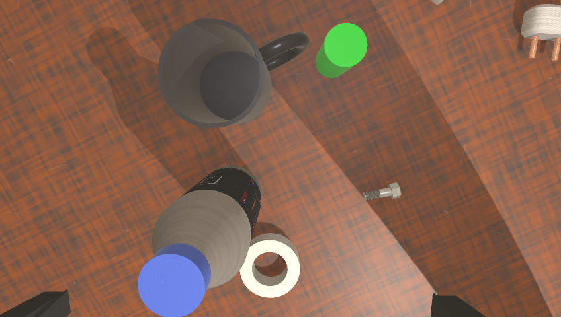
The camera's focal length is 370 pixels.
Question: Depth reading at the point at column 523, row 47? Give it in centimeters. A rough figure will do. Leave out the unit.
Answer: 32

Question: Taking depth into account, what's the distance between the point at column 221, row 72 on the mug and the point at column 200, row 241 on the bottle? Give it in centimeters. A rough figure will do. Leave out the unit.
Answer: 18

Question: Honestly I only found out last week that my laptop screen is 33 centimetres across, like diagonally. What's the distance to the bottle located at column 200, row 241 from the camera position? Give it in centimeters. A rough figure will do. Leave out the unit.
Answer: 18

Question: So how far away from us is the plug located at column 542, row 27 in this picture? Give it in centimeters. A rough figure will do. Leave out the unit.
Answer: 29

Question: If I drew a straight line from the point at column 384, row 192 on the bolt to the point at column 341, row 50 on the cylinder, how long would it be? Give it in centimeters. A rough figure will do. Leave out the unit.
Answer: 14

